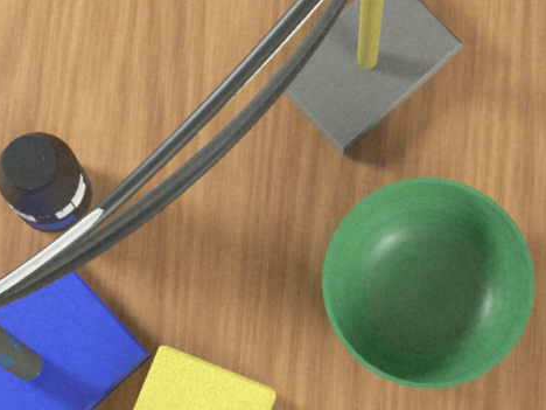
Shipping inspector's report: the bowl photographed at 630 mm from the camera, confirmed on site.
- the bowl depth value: 630 mm
